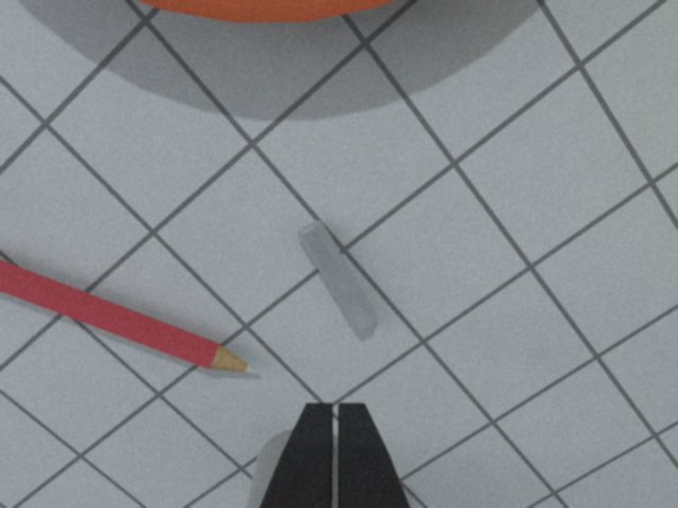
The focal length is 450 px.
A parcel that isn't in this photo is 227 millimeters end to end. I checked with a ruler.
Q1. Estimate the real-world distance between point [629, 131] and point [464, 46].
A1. 53 millimeters

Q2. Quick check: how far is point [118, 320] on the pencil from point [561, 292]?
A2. 137 millimeters

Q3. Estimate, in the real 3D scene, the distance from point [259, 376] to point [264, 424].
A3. 20 millimeters

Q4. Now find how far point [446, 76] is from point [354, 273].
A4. 62 millimeters

